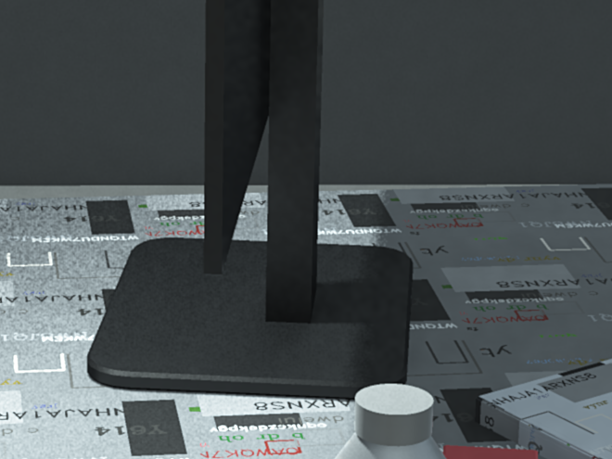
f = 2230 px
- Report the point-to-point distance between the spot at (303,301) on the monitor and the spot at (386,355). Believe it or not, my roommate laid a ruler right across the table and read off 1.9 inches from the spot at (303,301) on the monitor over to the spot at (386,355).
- 1.9 inches
